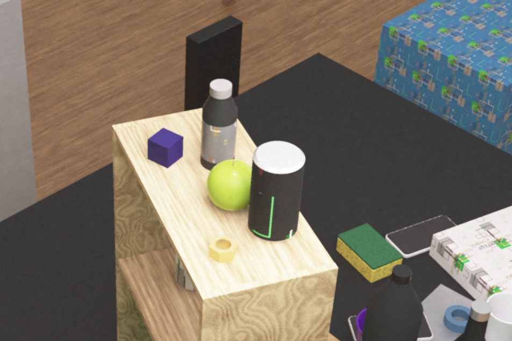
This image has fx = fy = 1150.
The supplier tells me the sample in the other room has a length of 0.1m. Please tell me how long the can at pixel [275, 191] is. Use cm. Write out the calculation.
Depth ~ 148.6 cm
Opposite edges: (271, 242), (280, 141)
Size in the image = sqrt((280 - 271)**2 + (242 - 141)**2) = 101 px
Actual size = depth * size in the image / focal length = 148.6 * 101 / 1150 = 13.1 cm
